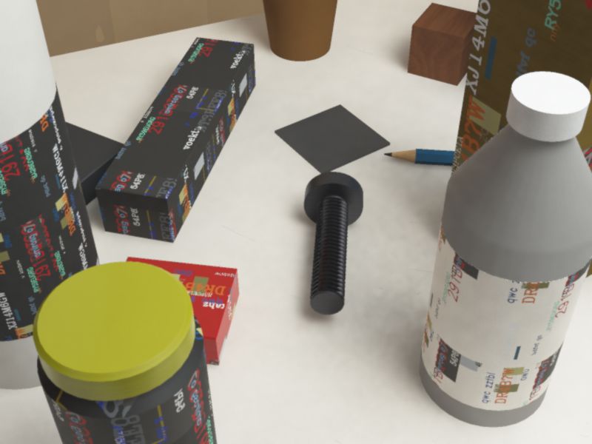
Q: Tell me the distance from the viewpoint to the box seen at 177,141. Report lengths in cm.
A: roughly 52.8 cm
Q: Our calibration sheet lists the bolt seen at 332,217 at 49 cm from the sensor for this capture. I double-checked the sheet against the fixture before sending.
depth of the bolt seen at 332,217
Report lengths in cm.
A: 49 cm
